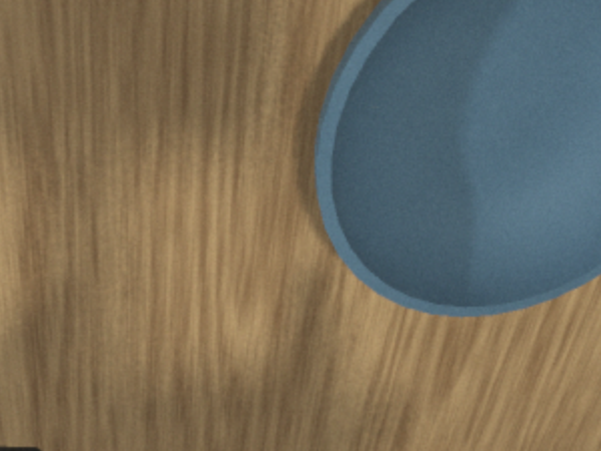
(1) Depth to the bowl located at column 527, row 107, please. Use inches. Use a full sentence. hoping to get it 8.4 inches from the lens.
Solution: Seen from the camera, the bowl located at column 527, row 107 lies at a depth of 7.3 inches.
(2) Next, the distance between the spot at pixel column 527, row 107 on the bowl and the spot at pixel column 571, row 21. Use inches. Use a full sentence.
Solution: The vector from the spot at pixel column 527, row 107 on the bowl to the spot at pixel column 571, row 21 has a length of 0.8 inches.
